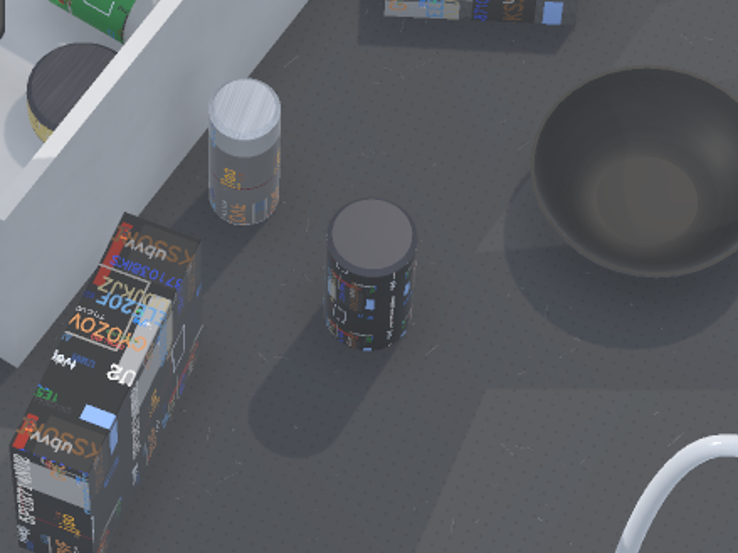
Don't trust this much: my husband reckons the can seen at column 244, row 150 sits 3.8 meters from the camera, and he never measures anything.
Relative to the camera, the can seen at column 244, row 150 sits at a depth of 3.15 meters.
